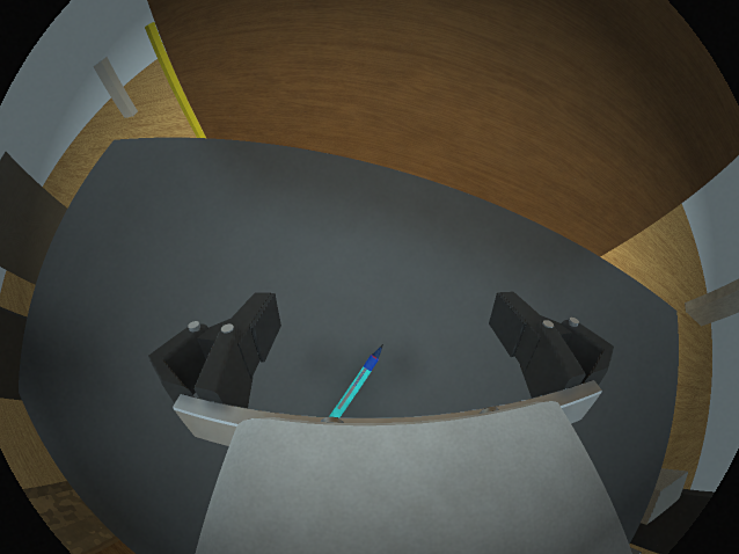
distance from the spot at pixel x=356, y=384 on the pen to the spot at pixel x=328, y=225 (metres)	0.16
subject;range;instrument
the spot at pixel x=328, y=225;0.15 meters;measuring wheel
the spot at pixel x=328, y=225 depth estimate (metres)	0.15
